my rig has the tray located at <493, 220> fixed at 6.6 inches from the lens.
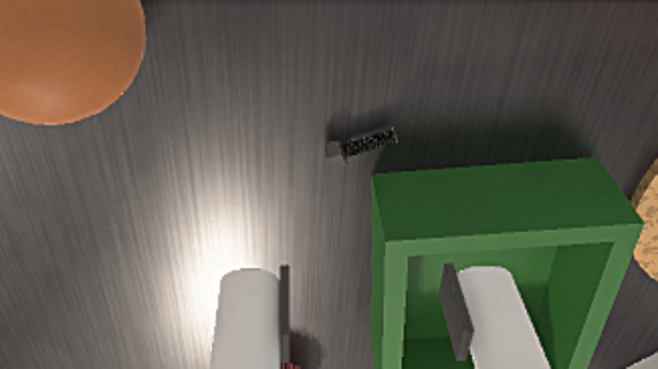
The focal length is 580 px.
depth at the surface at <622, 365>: 10.6 inches
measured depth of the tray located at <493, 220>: 6.6 inches
